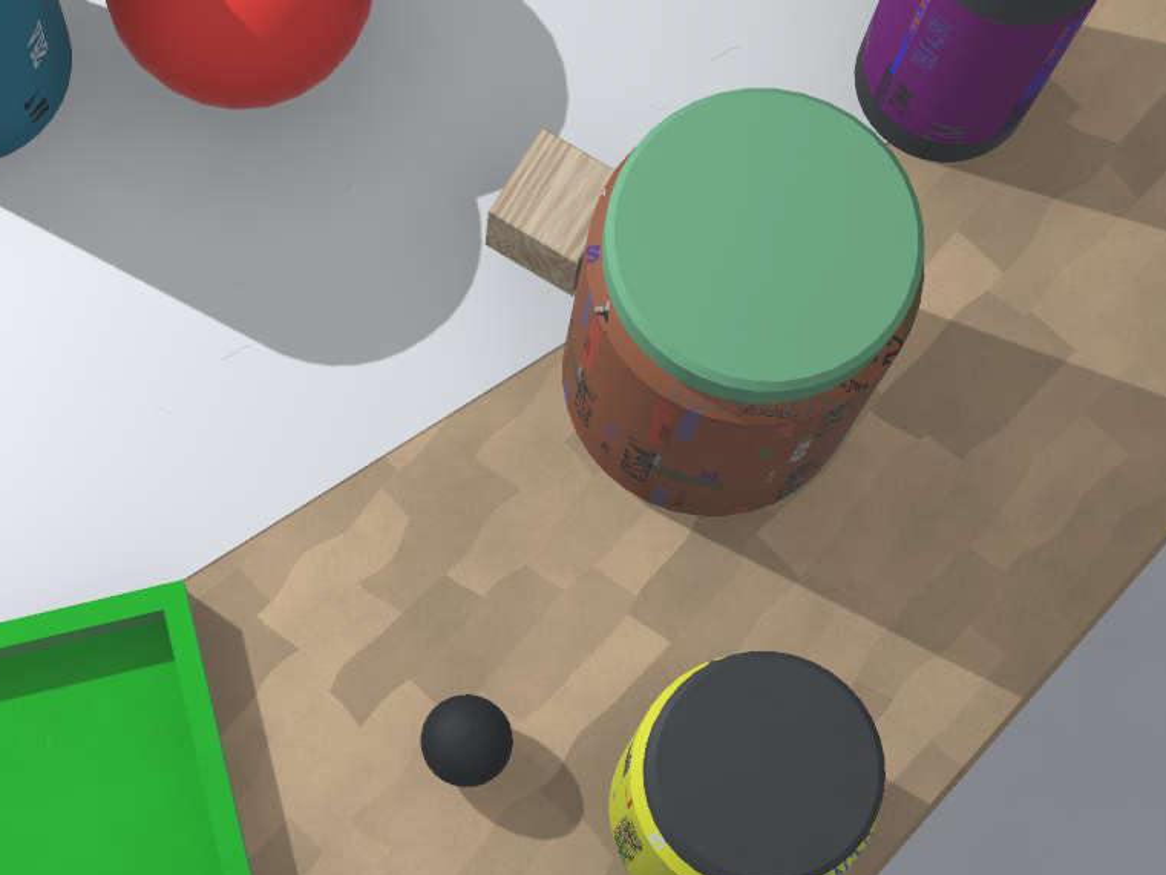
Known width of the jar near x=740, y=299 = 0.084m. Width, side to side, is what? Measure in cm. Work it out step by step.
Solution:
True size = 8.4 cm (your figure)
Answer: 8.4 cm
